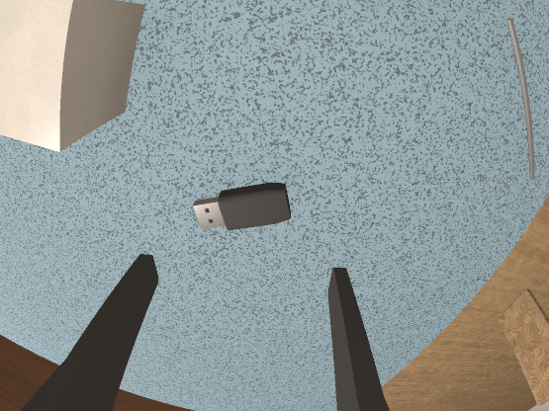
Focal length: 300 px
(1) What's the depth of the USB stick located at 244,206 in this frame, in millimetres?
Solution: 119 mm
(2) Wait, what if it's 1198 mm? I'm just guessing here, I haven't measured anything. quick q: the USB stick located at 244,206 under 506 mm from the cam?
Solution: yes
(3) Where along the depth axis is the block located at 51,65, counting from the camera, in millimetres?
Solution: 59 mm
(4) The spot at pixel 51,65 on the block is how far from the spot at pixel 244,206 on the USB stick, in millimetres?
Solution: 85 mm
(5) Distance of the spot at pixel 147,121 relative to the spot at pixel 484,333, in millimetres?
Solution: 1846 mm
